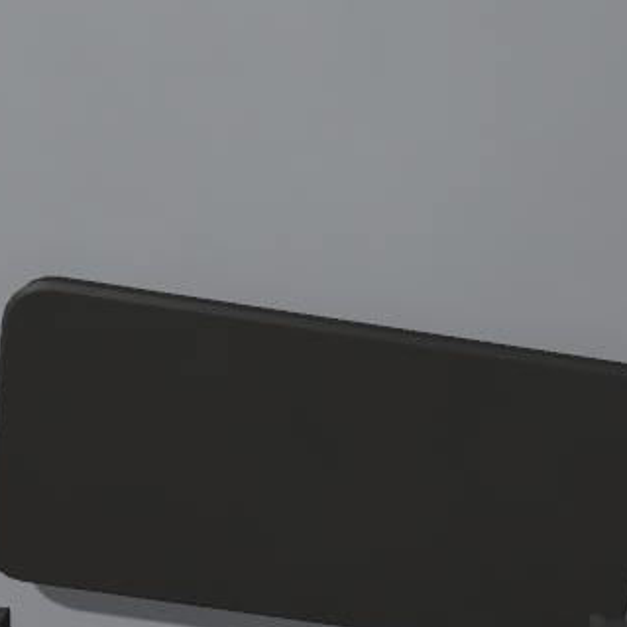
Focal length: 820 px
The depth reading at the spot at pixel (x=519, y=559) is 20.3 cm.
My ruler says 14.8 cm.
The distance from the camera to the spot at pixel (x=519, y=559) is 14.8 cm.
